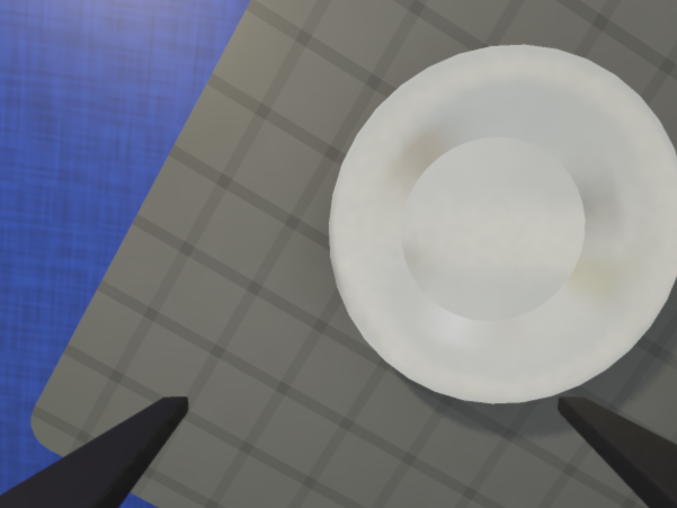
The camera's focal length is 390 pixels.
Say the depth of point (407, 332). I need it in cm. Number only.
18.9
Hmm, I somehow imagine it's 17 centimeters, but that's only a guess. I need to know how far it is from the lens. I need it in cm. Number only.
18.9
